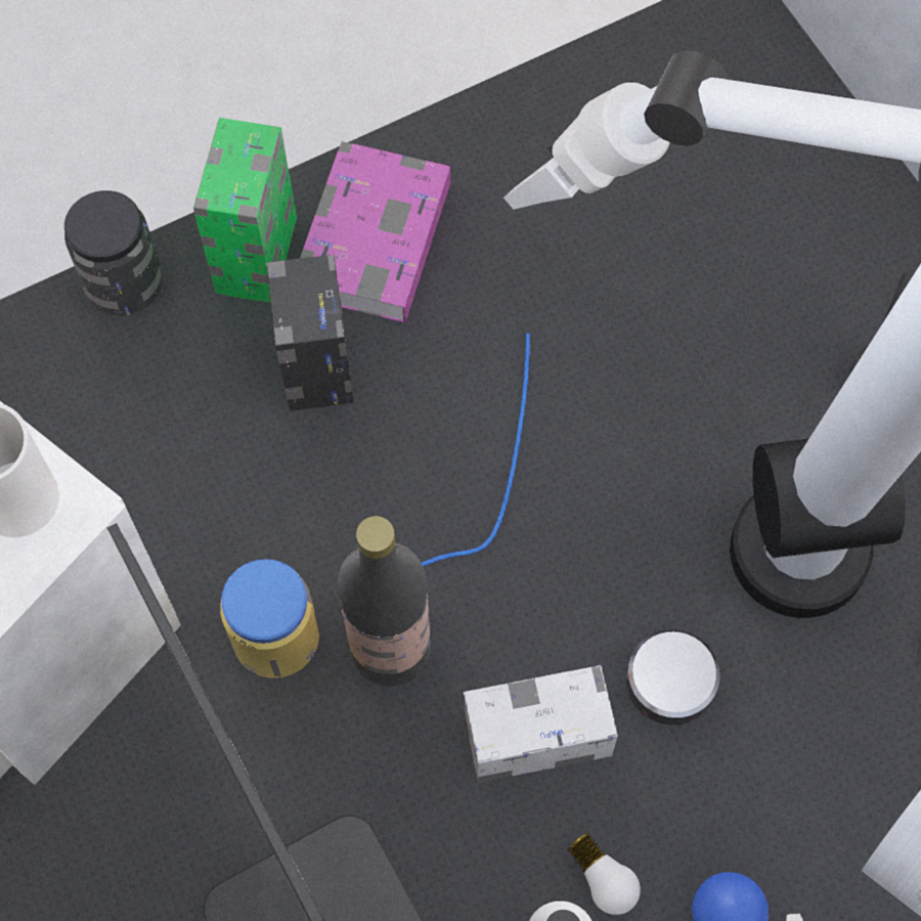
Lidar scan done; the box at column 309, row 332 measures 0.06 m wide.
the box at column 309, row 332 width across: 0.06 m.
